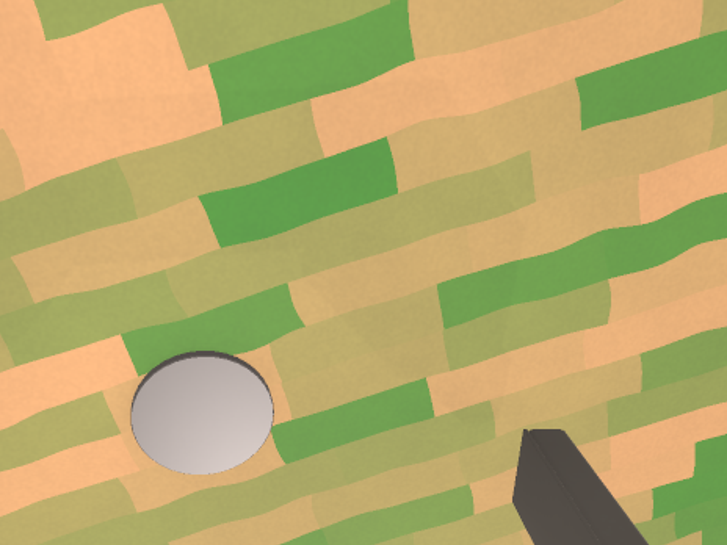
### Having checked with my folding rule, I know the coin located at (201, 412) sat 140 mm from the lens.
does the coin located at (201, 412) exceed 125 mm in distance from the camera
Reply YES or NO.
YES

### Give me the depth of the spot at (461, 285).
146 mm

